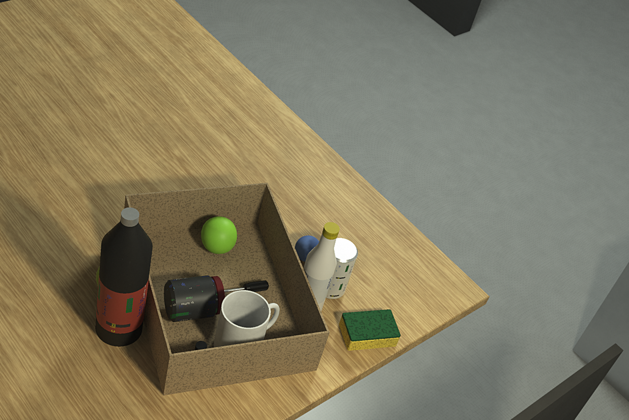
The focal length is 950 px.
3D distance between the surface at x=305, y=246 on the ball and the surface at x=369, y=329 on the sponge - 0.23 metres
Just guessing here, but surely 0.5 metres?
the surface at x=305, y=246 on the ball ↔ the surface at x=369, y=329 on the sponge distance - 0.23 metres
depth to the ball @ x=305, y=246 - 1.99 metres
